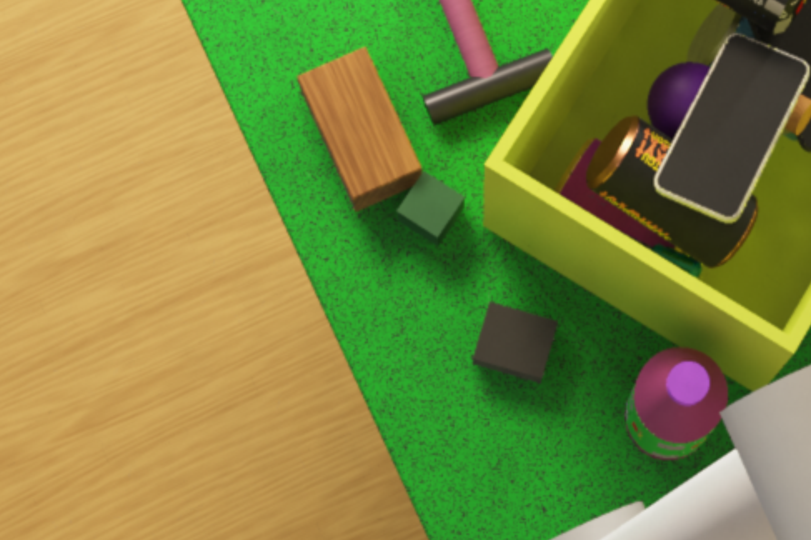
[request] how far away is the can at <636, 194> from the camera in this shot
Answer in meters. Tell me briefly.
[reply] The z-distance from the camera to the can at <636, 194> is 1.81 meters.
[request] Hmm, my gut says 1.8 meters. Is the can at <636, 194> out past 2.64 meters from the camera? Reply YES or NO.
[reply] NO
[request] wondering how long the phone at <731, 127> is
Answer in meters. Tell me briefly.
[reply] The span of the phone at <731, 127> along its longest direction is 0.14 meters.
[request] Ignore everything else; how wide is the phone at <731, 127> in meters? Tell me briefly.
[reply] For the phone at <731, 127>, the width is 0.07 meters.
